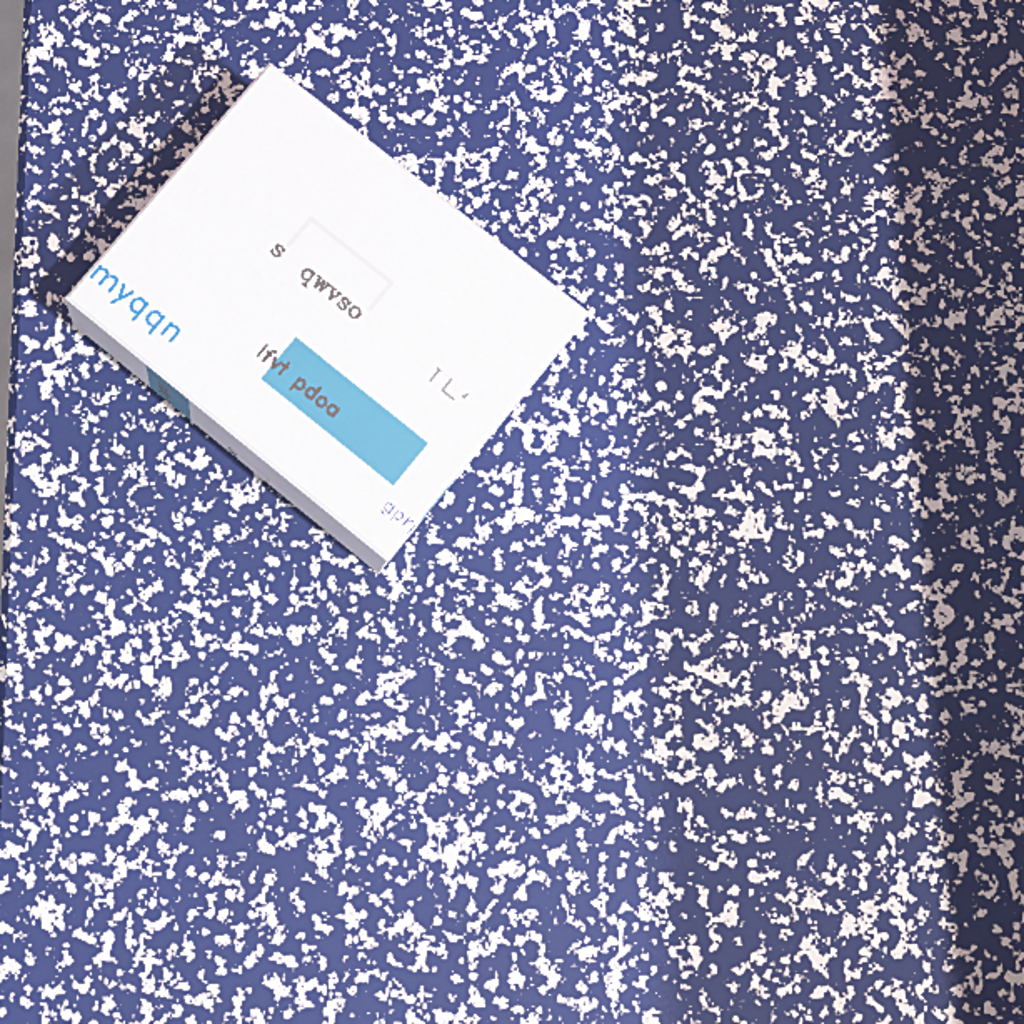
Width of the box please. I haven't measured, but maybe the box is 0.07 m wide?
0.088 m
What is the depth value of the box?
0.445 m
